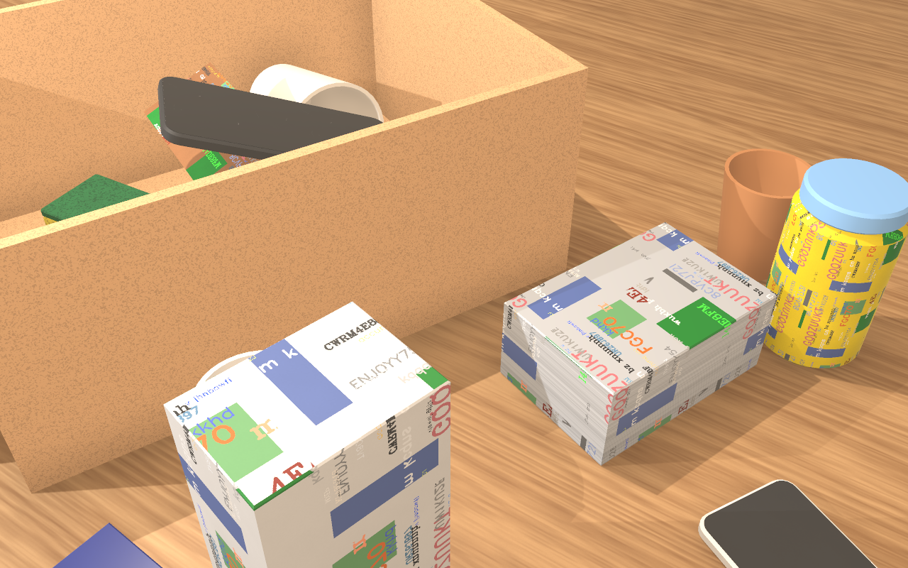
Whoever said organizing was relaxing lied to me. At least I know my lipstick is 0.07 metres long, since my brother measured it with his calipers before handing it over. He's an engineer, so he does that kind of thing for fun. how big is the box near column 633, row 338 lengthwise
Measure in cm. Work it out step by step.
Distance from the camera: about 58.6 cm
Edges: (529, 399), (734, 266)
Apparent size = sqrt((734 - 529)^2 + (399 - 266)^2) = 244 px
Focal length: about 890 px
True size = distance from the camera * apparent size / focal length = 58.6 * 244 / 890 = 16.1 cm
